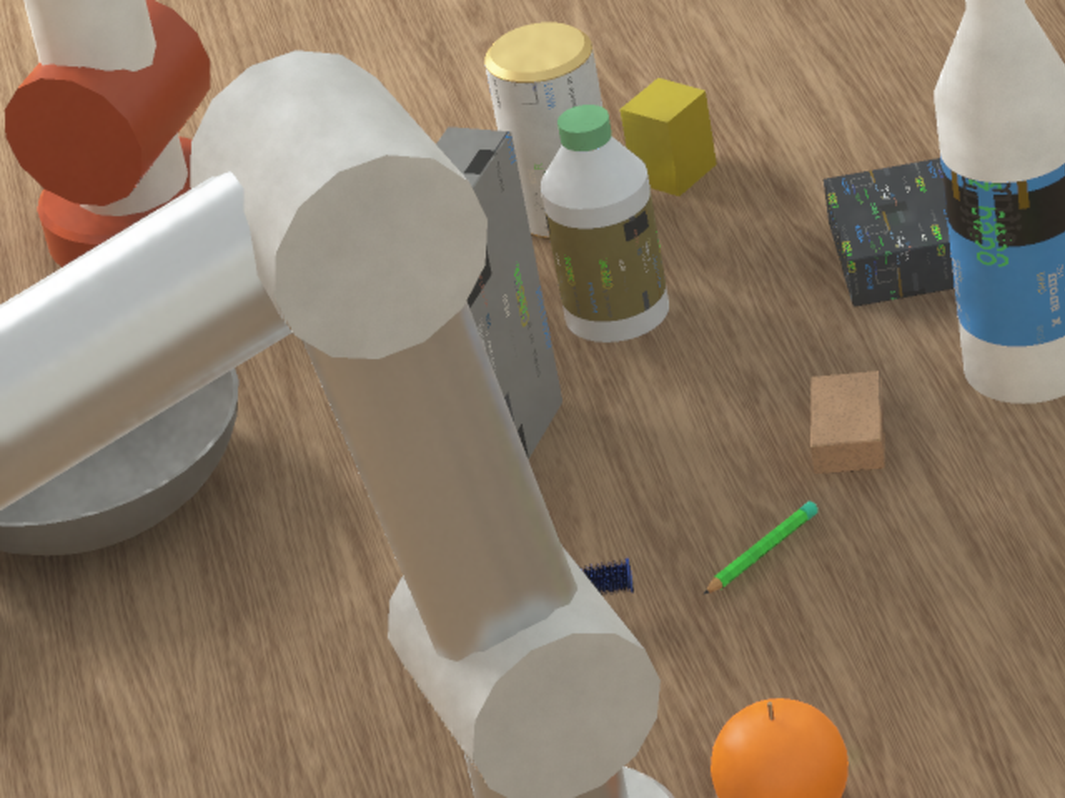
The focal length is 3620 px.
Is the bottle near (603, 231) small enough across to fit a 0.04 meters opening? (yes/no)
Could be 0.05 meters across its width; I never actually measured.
No.

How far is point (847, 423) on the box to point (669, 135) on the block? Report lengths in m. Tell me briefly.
0.3 meters

